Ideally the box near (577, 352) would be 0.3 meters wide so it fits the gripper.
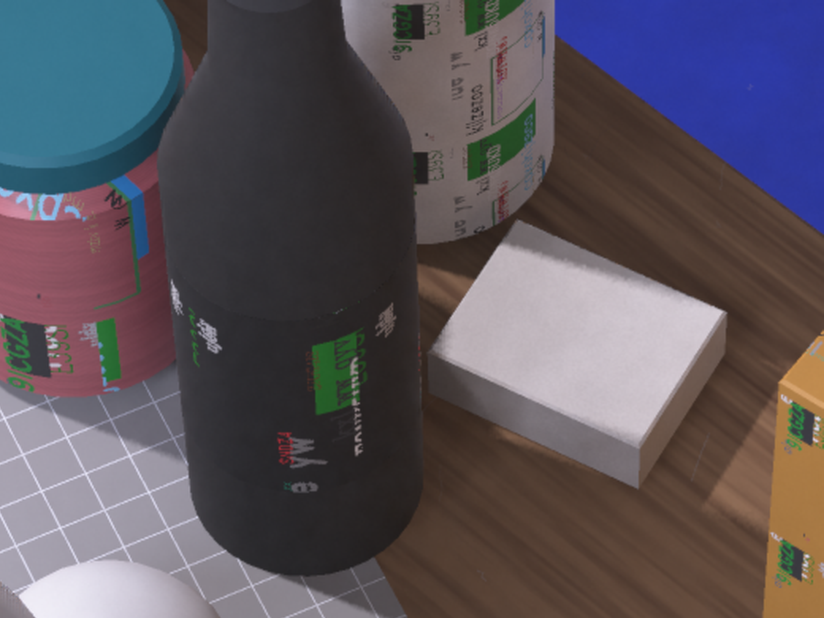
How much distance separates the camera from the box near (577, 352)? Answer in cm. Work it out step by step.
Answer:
True size ≈ 6.4 cm
Edges: (464, 300), (691, 404)
Size in the image = √((691 - 464)² + (404 - 300)²) = 250 px
Focal length ≈ 5290 px
Distance from the camera = focal length · true size / size in the image = 5290 · 6.4 / 250 = 135.4 cm
